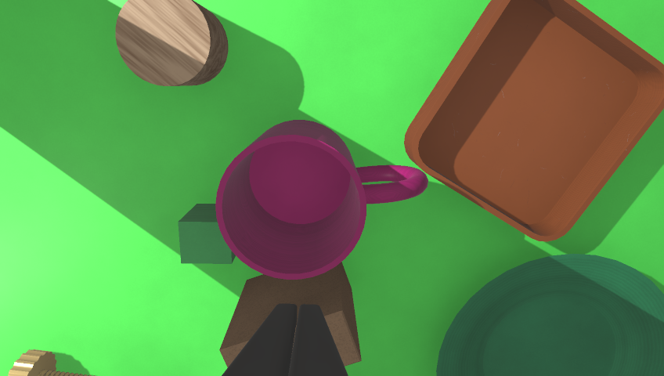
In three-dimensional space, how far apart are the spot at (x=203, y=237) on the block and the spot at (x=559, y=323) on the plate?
As the crow flies, the spot at (x=203, y=237) on the block to the spot at (x=559, y=323) on the plate is 9.8in.
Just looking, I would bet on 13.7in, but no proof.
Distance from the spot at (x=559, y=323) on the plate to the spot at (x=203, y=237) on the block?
The 3D distance between the spot at (x=203, y=237) on the block and the spot at (x=559, y=323) on the plate comes to 9.8in.
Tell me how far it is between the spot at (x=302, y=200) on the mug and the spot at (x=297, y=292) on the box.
In the real scene, the spot at (x=302, y=200) on the mug and the spot at (x=297, y=292) on the box are separated by 2.4in, point to point.
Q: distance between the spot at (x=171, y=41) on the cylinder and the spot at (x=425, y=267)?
The 3D distance between the spot at (x=171, y=41) on the cylinder and the spot at (x=425, y=267) comes to 8.3in.
